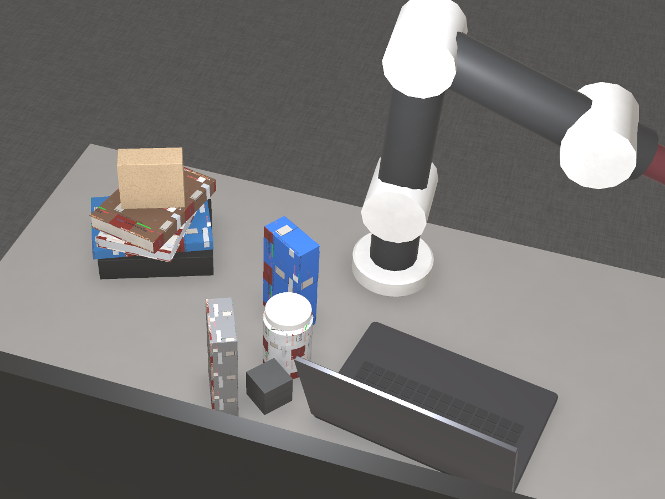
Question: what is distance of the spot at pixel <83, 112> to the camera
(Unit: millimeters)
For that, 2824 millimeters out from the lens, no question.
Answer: 2824 millimeters

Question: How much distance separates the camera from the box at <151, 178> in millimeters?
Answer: 1457 millimeters

